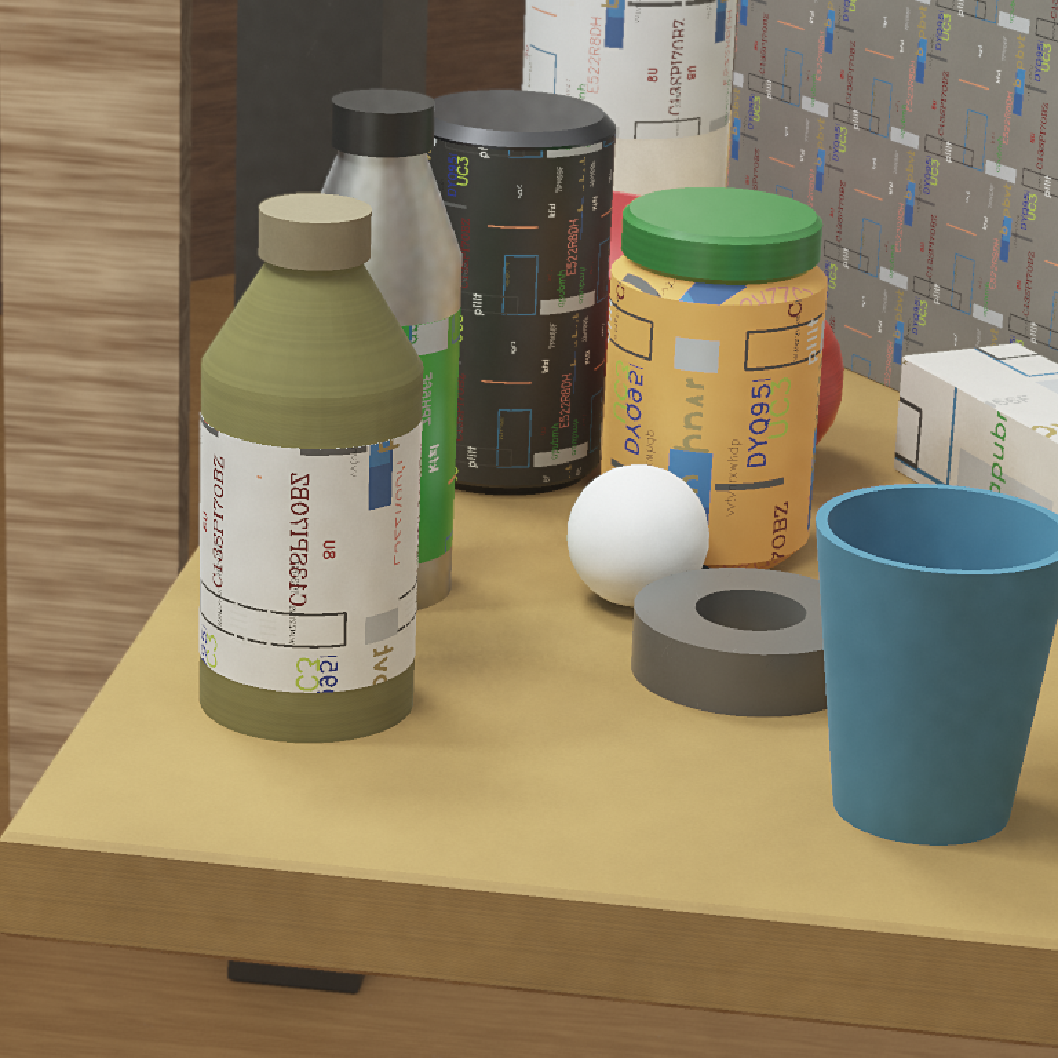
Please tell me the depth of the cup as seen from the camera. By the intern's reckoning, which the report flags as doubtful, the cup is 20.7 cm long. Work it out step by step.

Real span ≈ 9.6 cm
Endpoints: (945, 485), (945, 845)
Apparent span = 845 − 485 = 360 px
Focal length ≈ 3450 px
Distance from the camera = focal length × real span ÷ apparent span = 3450 × 9.6 ÷ 360 = 92.0 cm
